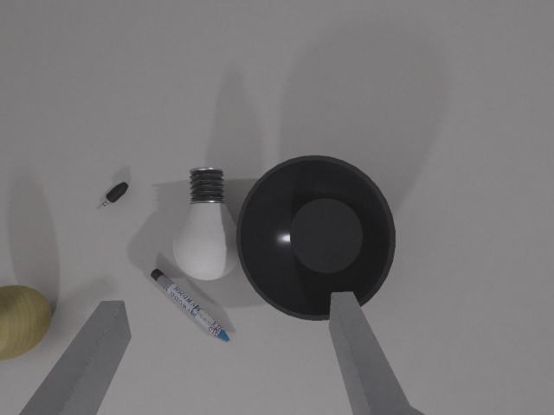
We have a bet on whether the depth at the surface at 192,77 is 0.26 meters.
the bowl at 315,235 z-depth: 0.24 meters.
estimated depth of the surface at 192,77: 0.3 meters.
